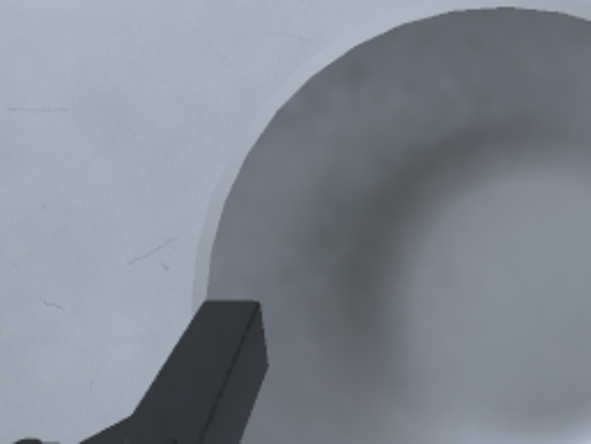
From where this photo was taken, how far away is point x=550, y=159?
21 centimetres.
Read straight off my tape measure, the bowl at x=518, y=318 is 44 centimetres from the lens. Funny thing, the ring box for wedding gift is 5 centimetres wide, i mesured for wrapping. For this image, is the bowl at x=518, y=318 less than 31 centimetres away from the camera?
No.
